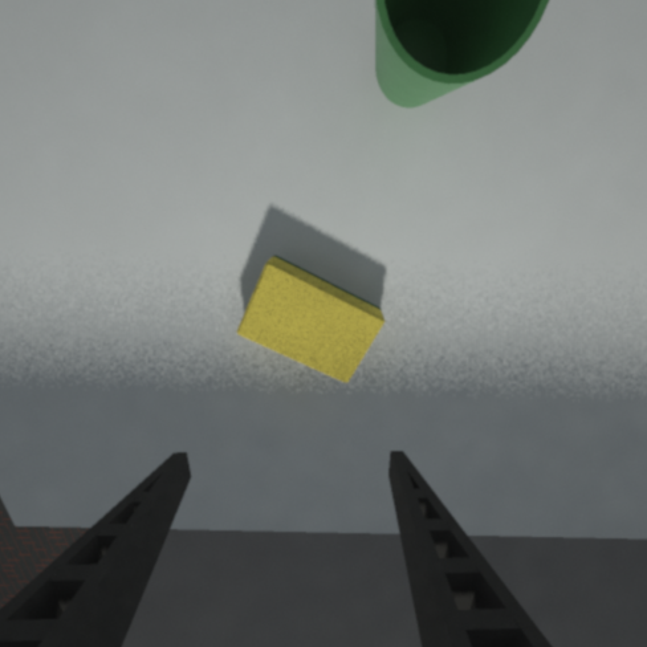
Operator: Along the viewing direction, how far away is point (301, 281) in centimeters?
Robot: 24.4
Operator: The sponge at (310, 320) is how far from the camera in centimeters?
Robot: 25.4
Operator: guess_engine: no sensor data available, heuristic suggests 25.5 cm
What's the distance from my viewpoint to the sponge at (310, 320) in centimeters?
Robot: 25.4
